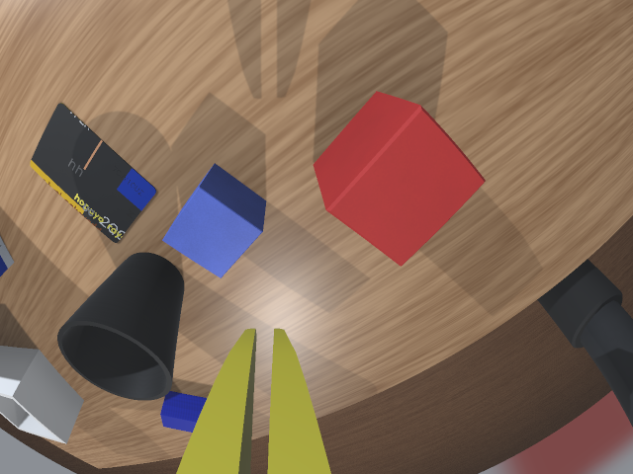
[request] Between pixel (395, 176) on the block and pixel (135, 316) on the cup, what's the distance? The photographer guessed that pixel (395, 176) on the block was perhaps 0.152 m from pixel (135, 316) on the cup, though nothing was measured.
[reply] 0.134 m
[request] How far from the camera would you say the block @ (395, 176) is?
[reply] About 0.114 m from the camera.
